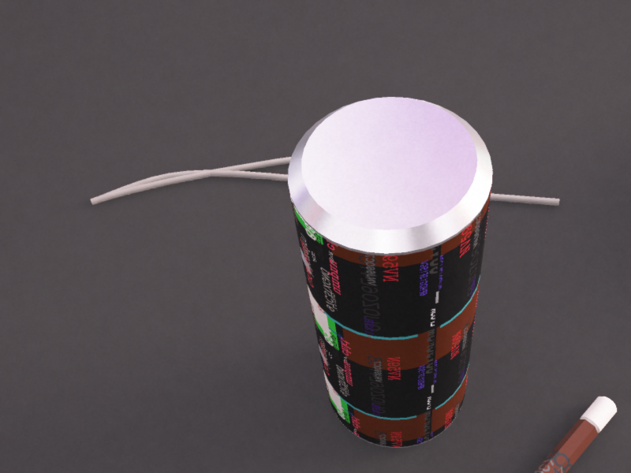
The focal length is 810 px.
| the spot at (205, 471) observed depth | 12 inches. |
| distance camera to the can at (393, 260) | 7.8 inches. |
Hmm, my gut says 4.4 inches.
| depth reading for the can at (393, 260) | 7.8 inches. |
